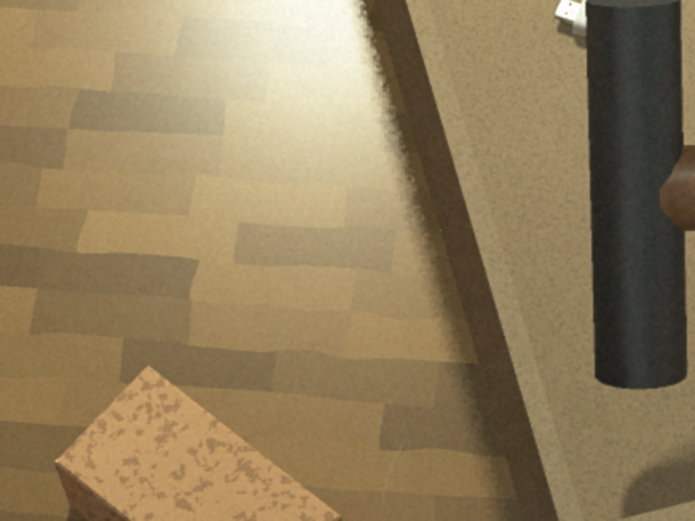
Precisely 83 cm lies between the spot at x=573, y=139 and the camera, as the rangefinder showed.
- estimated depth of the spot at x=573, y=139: 83 cm
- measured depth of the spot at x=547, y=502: 71.2 cm
